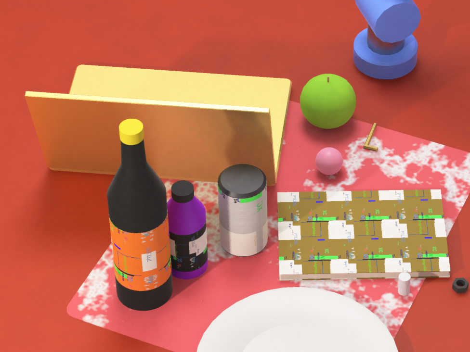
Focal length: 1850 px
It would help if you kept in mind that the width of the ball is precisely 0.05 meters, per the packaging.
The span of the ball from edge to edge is 0.05 meters.
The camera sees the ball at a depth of 3.42 meters.
